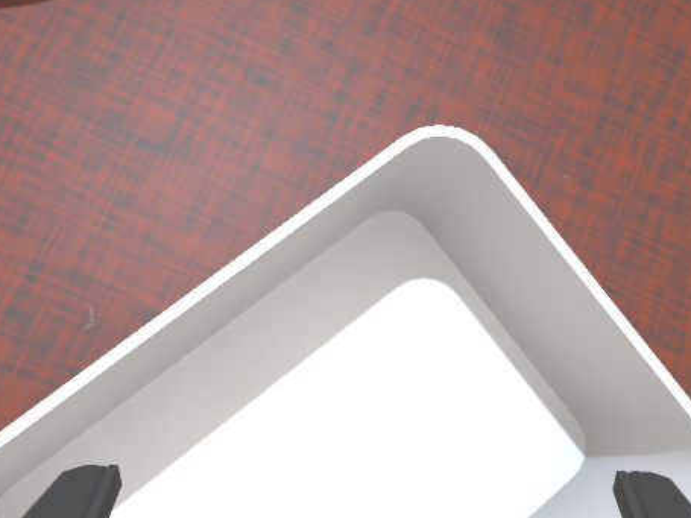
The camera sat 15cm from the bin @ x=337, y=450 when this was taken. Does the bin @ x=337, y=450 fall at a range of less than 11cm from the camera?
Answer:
no
